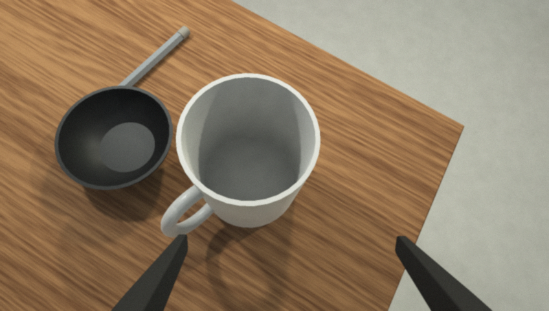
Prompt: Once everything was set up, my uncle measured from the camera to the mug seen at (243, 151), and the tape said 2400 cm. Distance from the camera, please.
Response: That 2400 cm doesn't fit this picture. I'd estimate 30.5 cm.

